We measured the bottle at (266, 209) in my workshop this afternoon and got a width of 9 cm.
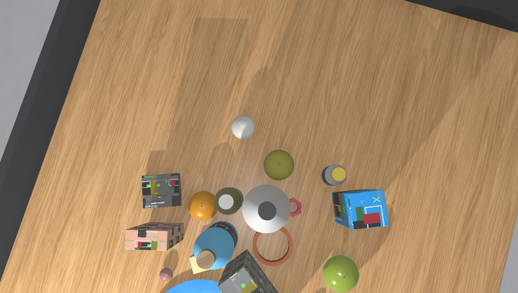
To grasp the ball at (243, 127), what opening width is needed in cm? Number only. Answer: 6
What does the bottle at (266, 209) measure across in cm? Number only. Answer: 9
